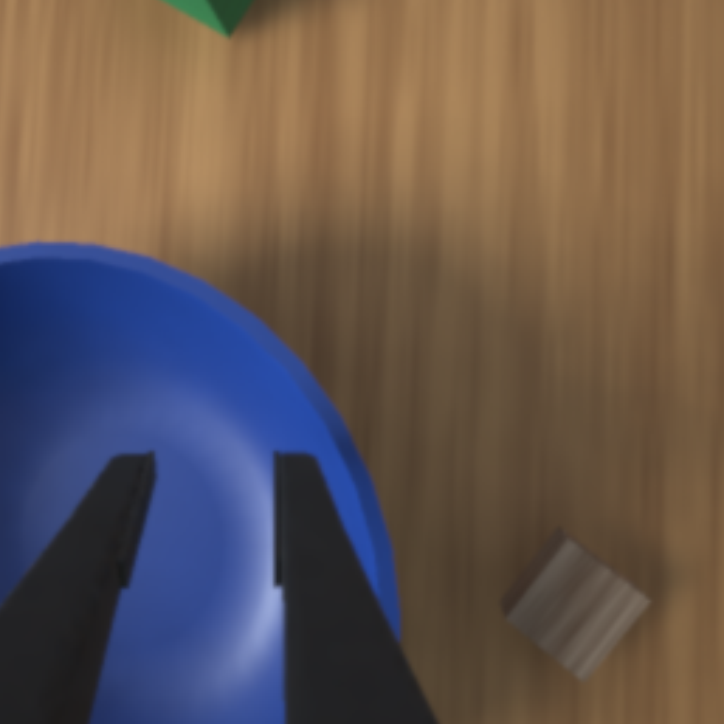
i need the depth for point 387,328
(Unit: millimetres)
149

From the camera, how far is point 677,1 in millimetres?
143

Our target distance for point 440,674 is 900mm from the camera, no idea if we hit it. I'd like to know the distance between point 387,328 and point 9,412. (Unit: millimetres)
91

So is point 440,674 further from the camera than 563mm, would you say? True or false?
False

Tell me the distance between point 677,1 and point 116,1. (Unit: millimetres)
129

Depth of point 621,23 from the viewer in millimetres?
144

